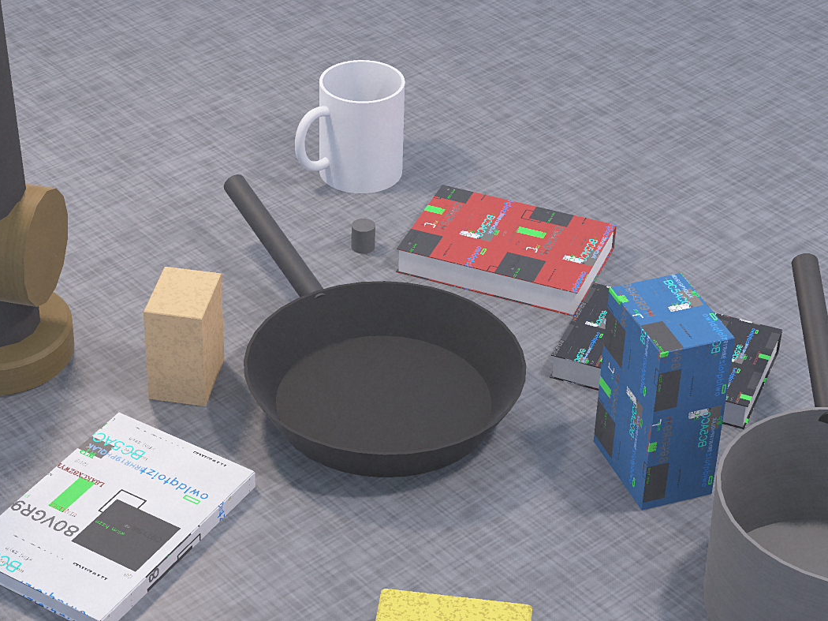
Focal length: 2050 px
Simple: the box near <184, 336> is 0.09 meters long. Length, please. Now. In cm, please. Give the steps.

True size ~ 9.0 cm (from the question)
No estimate is needed, so the answer is 9.0 cm.
